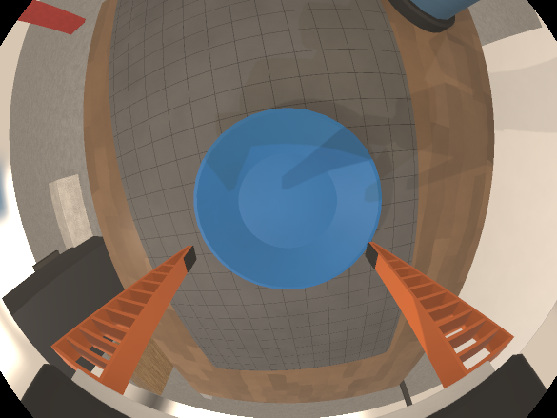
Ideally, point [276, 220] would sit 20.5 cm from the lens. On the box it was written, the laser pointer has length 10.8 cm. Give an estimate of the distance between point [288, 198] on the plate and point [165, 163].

Roughly 12.4 cm.

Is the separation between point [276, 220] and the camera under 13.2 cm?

No.

